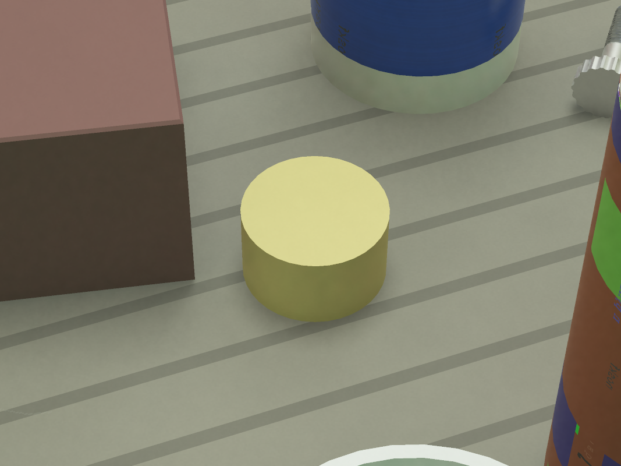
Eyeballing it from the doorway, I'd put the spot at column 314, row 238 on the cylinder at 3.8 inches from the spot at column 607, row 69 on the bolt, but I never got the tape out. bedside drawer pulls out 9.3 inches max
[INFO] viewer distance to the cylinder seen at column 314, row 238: 16.6 inches
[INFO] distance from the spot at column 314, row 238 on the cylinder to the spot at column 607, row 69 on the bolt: 4.3 inches
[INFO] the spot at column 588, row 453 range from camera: 14.2 inches
